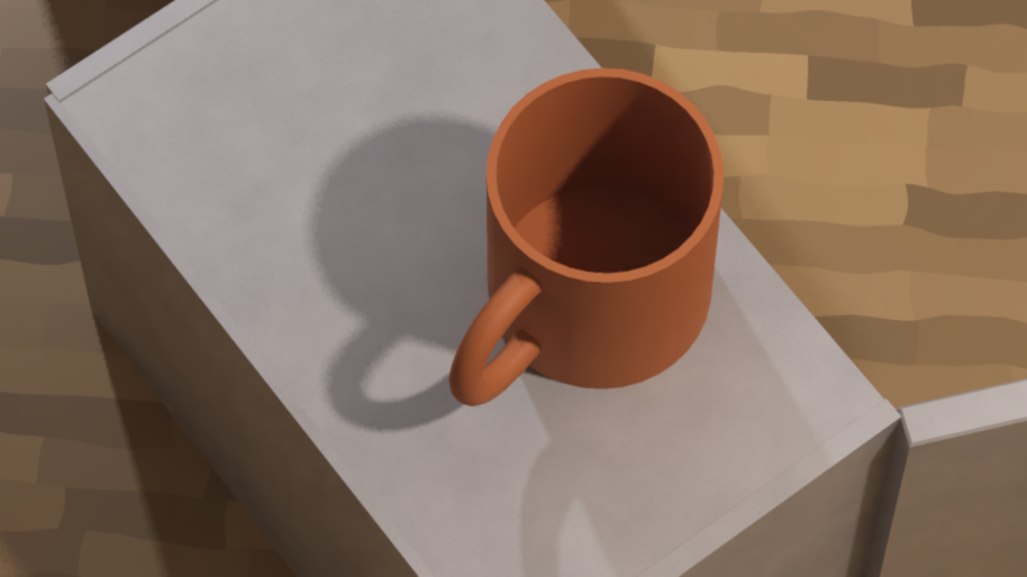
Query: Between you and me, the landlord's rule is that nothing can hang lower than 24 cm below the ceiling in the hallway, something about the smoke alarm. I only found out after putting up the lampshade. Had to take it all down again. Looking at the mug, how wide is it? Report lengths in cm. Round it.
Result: ~7 cm
